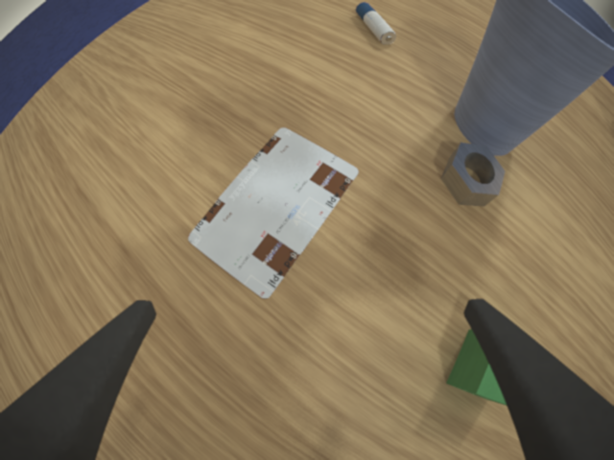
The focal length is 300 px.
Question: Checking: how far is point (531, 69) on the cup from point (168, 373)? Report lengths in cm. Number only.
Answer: 22.9

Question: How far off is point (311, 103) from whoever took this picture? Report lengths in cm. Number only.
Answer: 17.8

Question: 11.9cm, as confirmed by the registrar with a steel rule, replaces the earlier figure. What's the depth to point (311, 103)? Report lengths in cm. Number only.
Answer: 11.9

